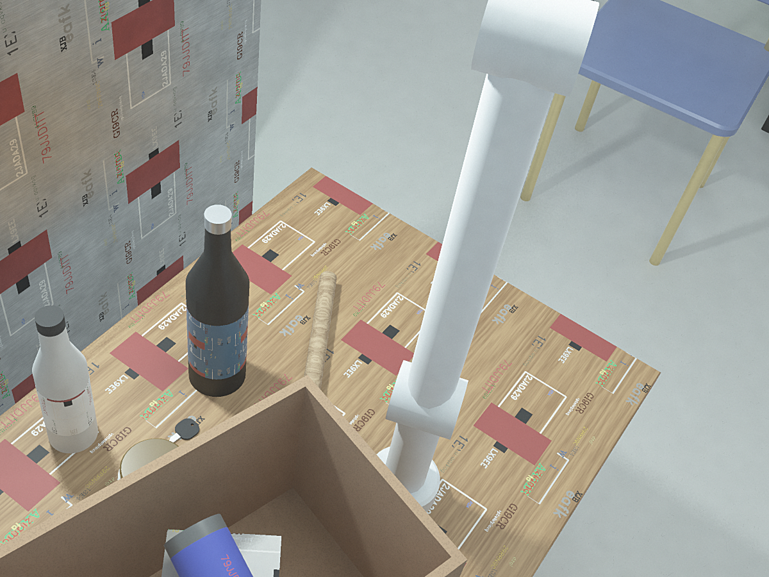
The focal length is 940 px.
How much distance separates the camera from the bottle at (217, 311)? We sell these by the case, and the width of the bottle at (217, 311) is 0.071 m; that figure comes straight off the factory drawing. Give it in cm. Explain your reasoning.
Actual span: about 7.1 cm (from the question)
Edges: (186, 300), (248, 300)
Span in the image = 248 - 186 = 62 px
Distance = focal length * actual span / span in the image = 940 * 7.1 / 62 = 107.6 cm
